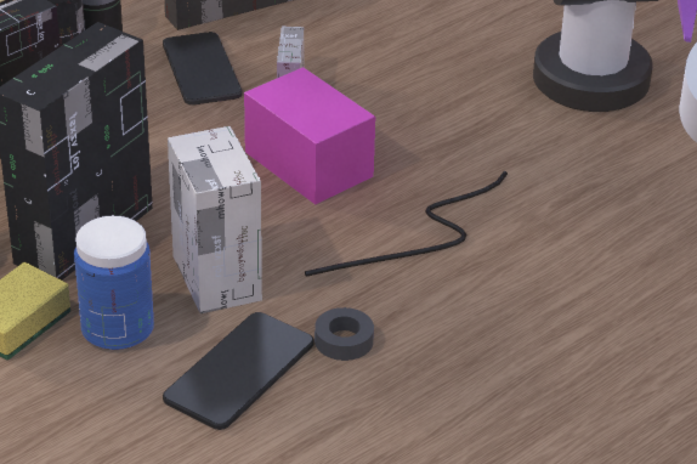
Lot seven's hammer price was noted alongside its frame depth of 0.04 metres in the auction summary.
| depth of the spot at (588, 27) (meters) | 2.2 |
